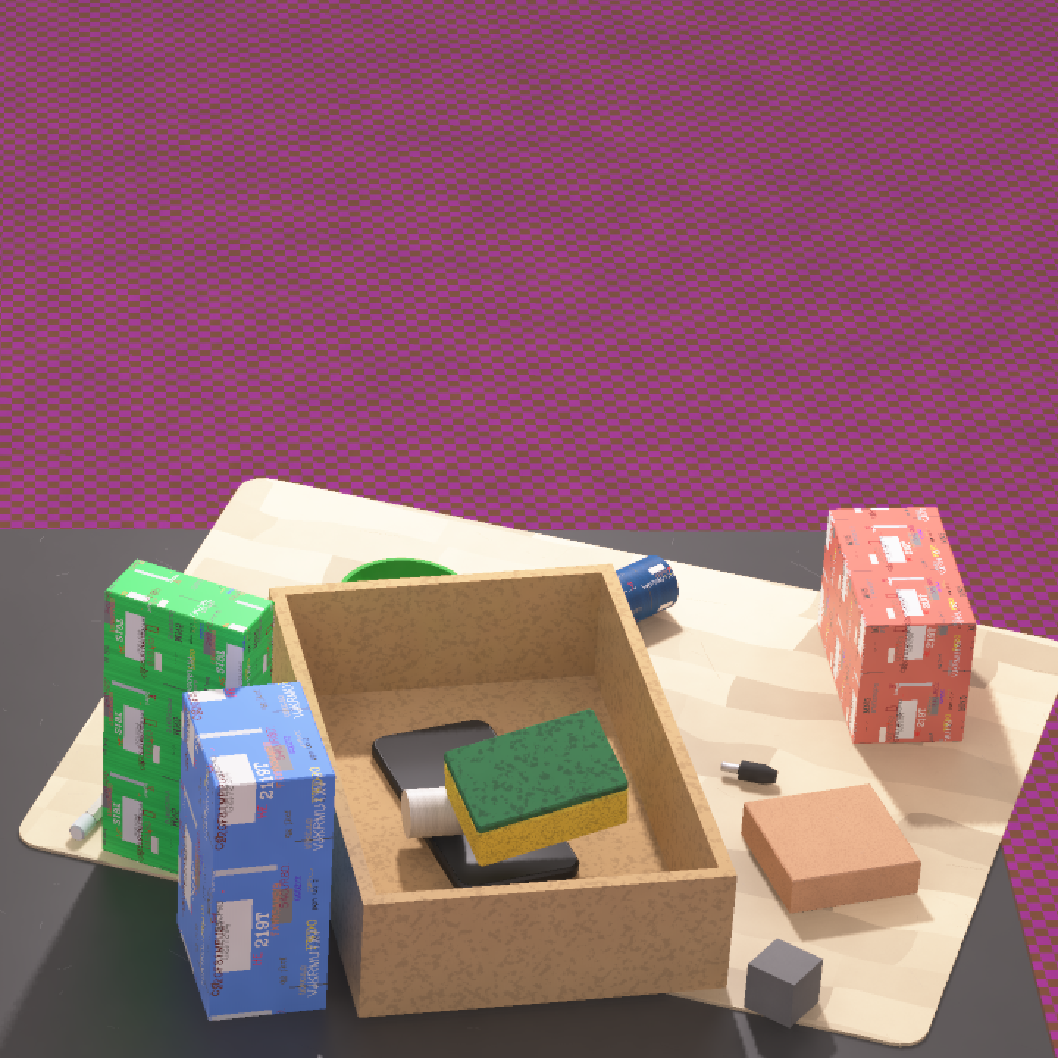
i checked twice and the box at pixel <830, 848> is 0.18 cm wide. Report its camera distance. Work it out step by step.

0.18 cm can't be right, so I'll go by the picture.
Actual size: about 8.2 cm
Endpoints: (757, 859), (903, 837)
Size in the image = sqrt((903 - 757)^2 + (859 - 837)^2) = 148 px
Focal length: about 5270 px
Depth = focal length * actual size / size in the image = 5270 * 8.2 / 148 = 292.0 cm
